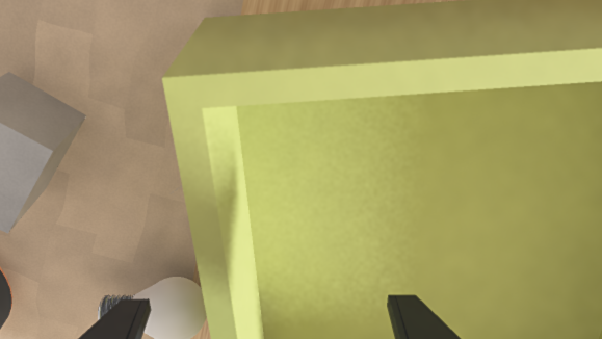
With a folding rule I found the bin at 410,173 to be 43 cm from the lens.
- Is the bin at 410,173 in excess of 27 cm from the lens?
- yes
